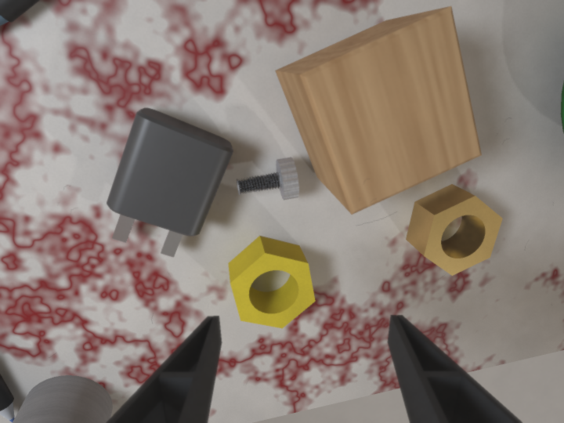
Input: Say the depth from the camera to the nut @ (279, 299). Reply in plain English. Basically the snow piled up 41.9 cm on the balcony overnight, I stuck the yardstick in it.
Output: It's roughly 20.9 cm from the lens.
